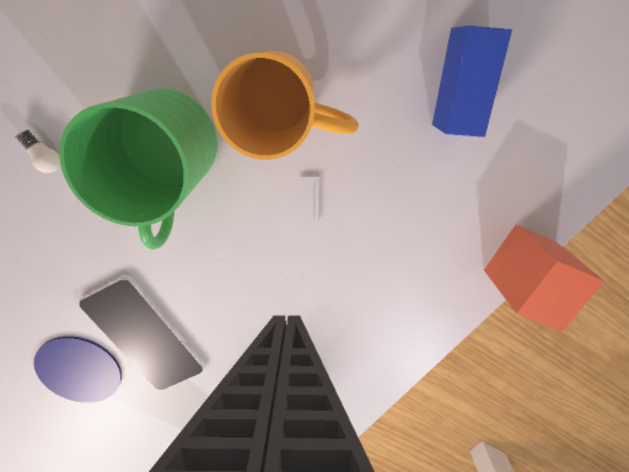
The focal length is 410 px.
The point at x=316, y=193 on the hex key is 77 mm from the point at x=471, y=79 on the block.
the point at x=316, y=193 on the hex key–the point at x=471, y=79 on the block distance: 77 mm
